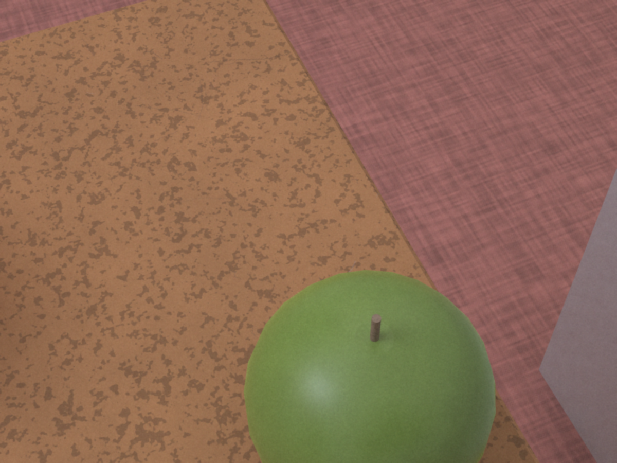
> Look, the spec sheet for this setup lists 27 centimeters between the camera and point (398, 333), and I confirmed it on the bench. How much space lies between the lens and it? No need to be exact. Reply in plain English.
The depth is 27 centimeters.
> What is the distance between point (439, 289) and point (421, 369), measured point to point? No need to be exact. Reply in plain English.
Straight line: 84 centimeters.
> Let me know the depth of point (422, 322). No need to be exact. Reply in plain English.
The depth is 27 centimeters.
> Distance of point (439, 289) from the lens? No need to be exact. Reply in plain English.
It's 110 centimeters away.
